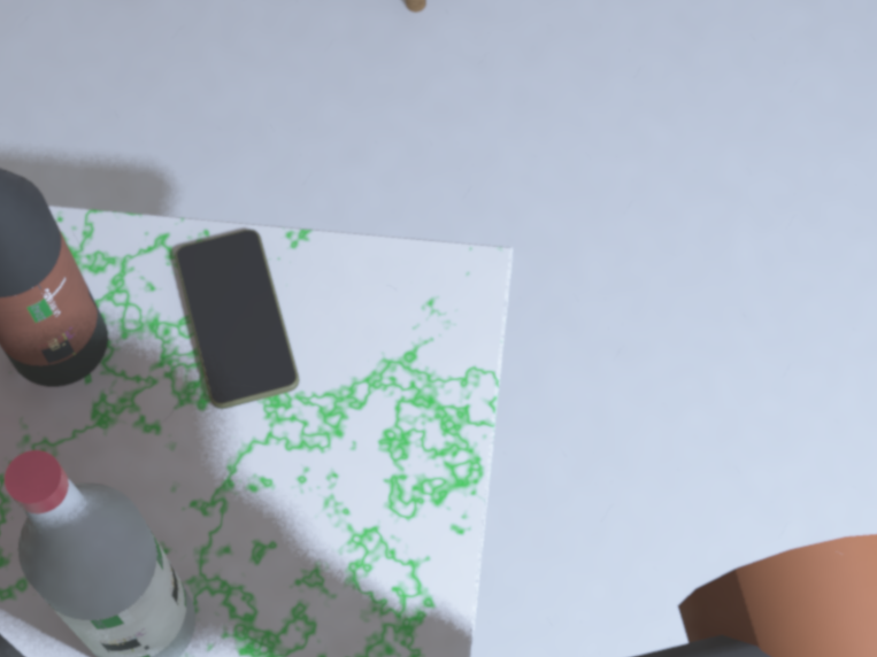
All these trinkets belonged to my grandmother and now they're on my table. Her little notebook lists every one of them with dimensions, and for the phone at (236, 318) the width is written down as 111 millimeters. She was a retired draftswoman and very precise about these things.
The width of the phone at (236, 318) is 111 millimeters.
